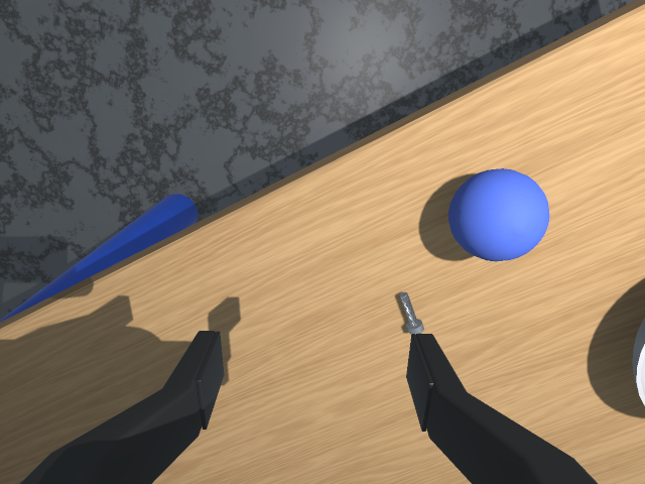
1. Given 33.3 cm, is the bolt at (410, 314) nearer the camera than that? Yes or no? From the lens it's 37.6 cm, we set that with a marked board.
No.
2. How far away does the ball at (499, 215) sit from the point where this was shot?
That's 28.1 cm.
